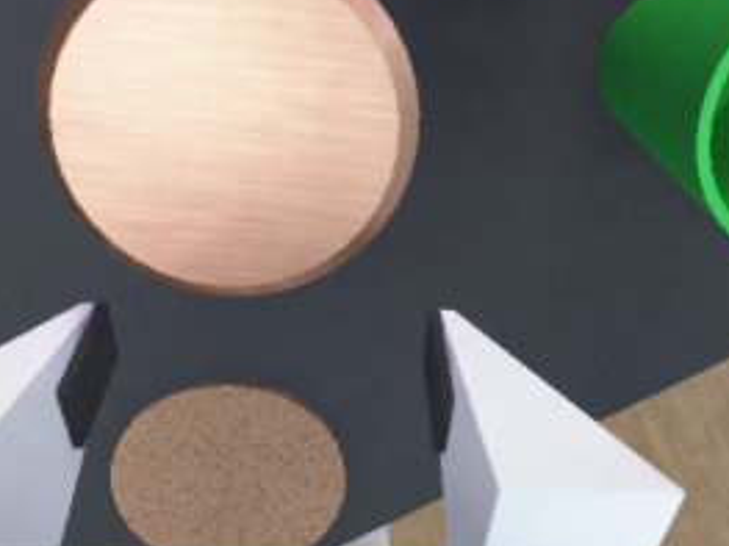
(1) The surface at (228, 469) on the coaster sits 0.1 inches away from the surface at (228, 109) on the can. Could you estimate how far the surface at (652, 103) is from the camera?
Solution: 6.9 inches
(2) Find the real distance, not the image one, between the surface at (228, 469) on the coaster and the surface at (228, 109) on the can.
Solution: About 8.6 inches, going by the photo. Is 0.1 inches a typo?
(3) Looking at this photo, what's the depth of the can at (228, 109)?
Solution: 4.1 inches
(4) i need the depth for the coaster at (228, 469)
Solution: 11.5 inches
